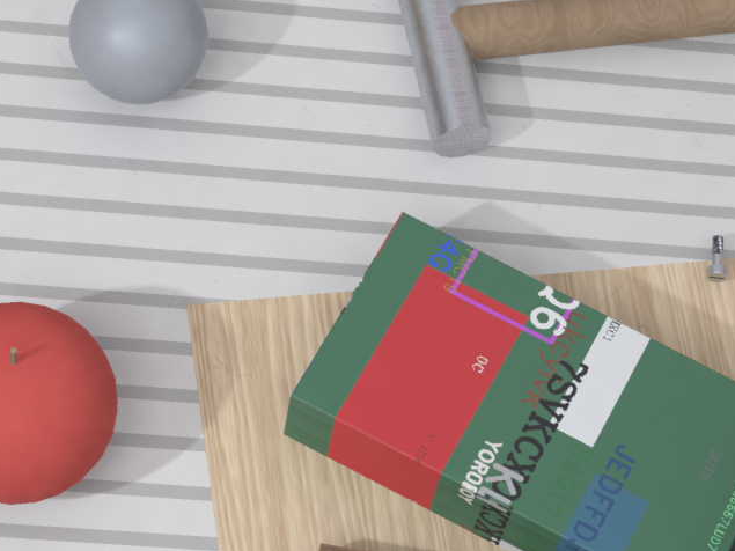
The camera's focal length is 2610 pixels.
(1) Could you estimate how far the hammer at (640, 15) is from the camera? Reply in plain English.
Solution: About 1172 mm.
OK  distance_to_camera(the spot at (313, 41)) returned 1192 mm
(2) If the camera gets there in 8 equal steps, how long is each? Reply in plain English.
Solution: That would be 149 mm.
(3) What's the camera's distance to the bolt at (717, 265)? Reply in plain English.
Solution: That's 1148 mm.
